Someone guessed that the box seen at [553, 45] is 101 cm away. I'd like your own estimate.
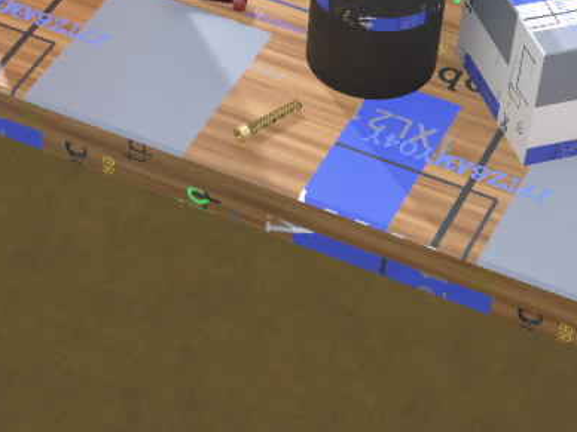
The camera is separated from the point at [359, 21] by 92.6 cm.
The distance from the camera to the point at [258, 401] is 188.6 cm.
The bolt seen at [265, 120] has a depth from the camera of 93.3 cm.
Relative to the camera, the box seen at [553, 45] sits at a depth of 89 cm.
